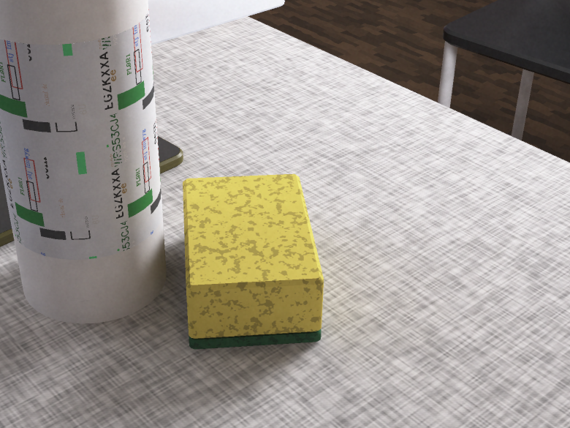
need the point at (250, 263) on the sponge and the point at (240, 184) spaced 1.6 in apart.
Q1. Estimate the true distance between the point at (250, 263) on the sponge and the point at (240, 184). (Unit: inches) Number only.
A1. 2.8

